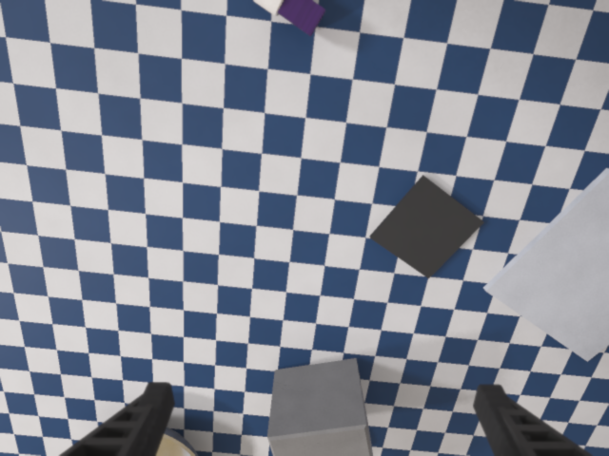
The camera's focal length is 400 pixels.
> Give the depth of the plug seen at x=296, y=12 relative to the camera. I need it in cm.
approx. 18 centimeters
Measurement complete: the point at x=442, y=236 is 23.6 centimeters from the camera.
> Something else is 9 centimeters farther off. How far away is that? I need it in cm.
32.6 centimeters
